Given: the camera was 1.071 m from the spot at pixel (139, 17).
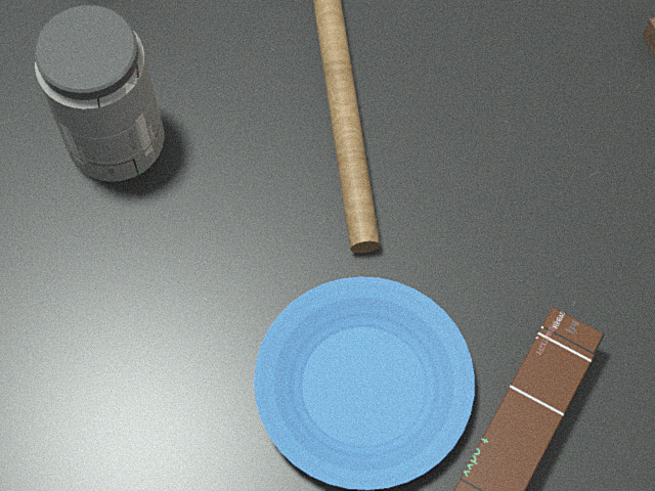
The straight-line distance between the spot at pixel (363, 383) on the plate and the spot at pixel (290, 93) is 0.263 m.
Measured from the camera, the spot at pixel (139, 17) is 1.071 m away.
